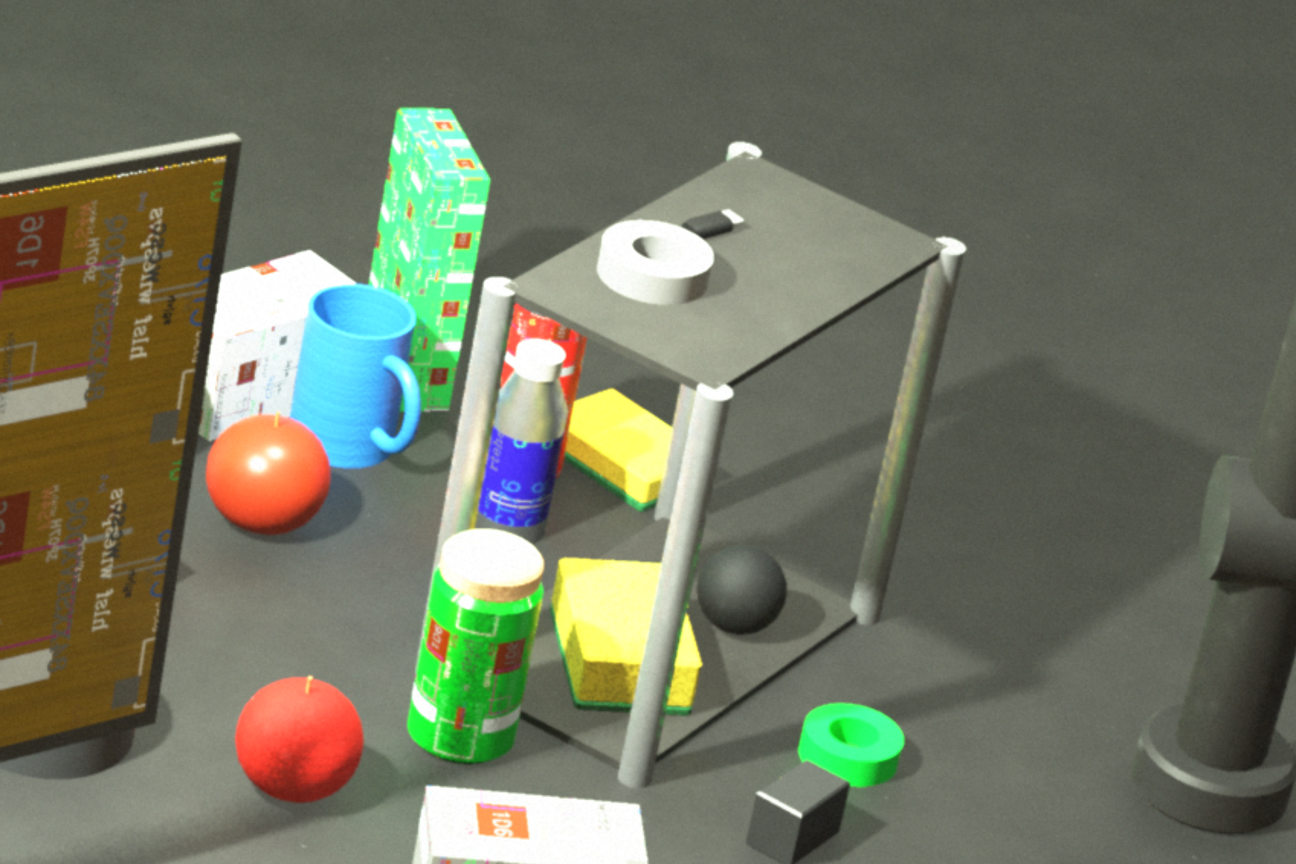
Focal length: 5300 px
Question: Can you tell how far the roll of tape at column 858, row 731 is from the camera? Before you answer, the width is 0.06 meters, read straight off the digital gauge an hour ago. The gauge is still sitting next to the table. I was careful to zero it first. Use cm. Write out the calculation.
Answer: Real span = 6.0 cm (as stated)
Opposite edges: (804, 733), (899, 756)
Span in pixels = sqrt((899 - 804)**2 + (756 - 733)**2) = 98 px
Distance from the camera = focal length * real span / span in pixels = 5300 * 6.0 / 98 = 324.5 cm
